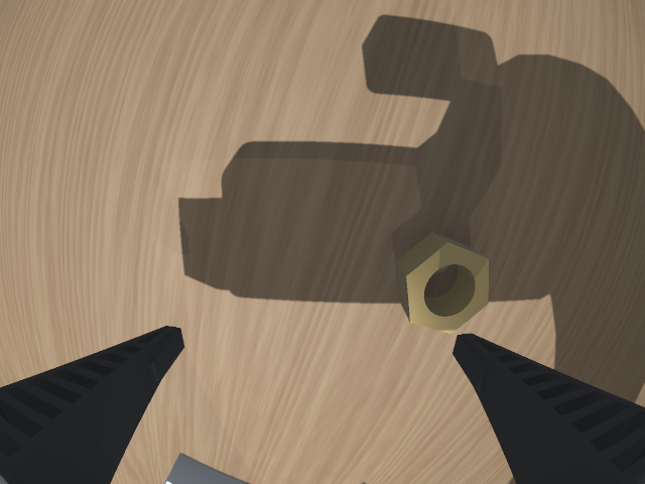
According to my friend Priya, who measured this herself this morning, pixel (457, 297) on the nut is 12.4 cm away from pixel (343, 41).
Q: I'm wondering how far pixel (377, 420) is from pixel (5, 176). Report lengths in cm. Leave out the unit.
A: 30.8
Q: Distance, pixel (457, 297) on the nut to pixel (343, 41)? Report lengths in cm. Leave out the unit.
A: 12.4
